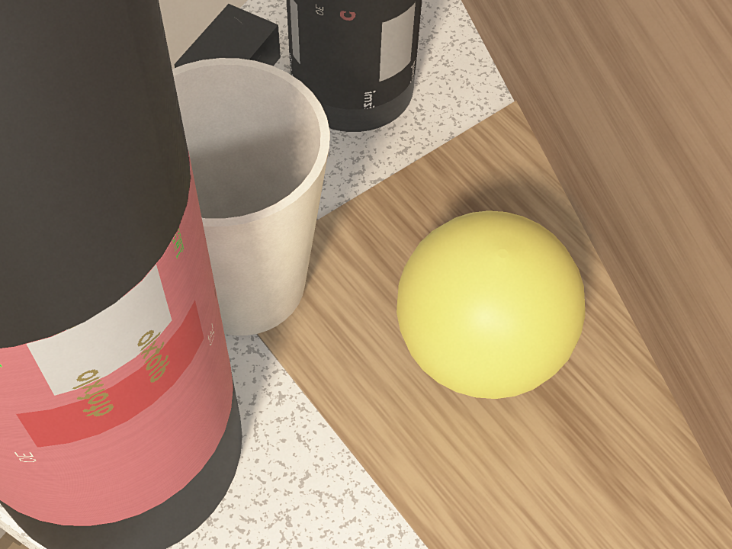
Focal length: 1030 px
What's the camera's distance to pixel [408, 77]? 0.443 m
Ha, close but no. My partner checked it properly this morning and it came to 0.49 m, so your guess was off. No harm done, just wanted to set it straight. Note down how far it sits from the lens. 0.49 m
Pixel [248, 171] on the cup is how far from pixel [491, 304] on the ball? 0.125 m
